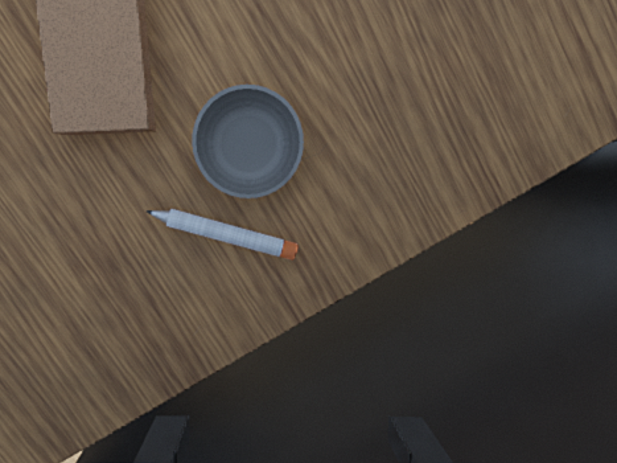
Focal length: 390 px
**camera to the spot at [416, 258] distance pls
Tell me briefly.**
Around 21.2 inches.

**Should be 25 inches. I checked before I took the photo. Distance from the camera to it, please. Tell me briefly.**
The answer is 25 inches.

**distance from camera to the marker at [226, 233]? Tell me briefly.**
The depth is 14.2 inches.

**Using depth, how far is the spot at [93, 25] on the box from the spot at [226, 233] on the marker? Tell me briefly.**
8.3 inches

